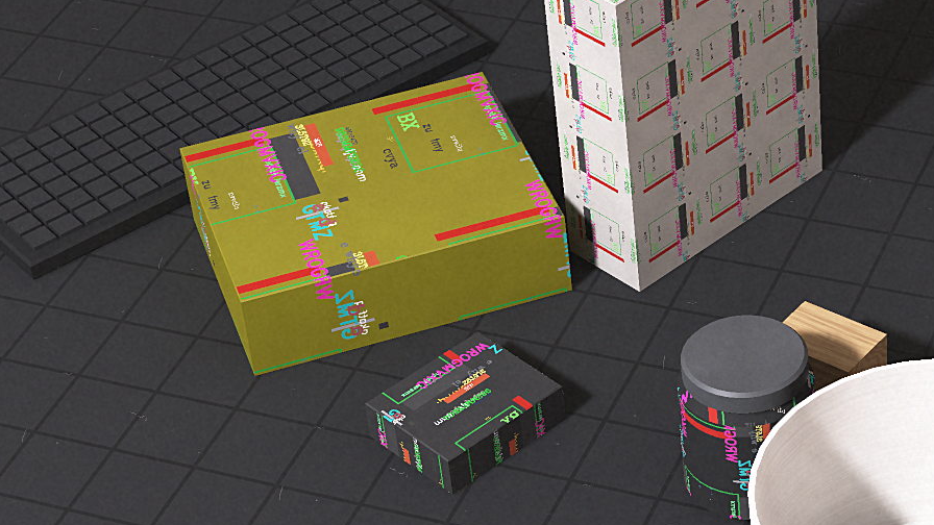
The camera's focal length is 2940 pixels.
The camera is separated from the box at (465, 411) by 1.7 metres.
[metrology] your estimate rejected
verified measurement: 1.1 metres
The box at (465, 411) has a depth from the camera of 1.1 metres.
